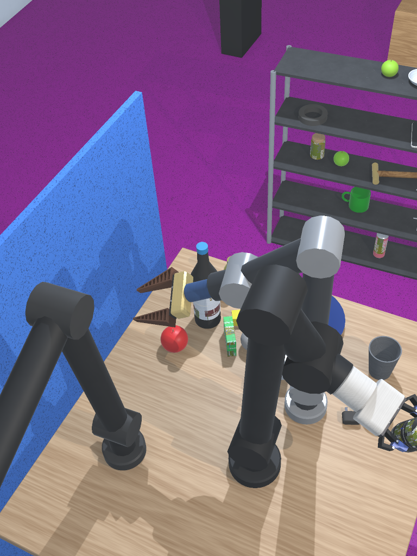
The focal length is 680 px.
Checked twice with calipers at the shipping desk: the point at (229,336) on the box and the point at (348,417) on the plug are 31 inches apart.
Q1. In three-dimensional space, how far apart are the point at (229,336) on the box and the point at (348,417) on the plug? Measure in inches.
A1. 31 inches

